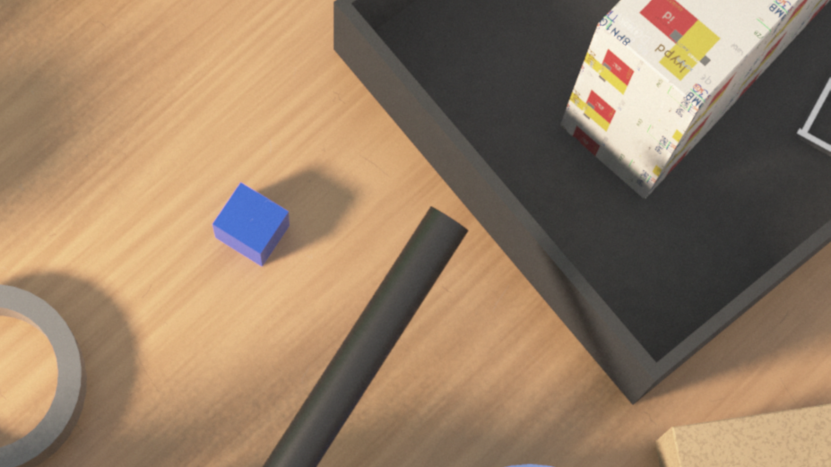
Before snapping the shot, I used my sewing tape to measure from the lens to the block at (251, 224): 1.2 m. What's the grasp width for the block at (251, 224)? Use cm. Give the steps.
Distance from the camera = 120.0 cm (from the question)
Endpoints: (224, 207), (278, 241)
Apparent size = √((278 - 224)² + (241 - 207)²) = 64 px
Focal length ≈ 1890 px
Physical size = distance from the camera × apparent size / focal length = 120.0 × 64 / 1890 = 4.1 cm
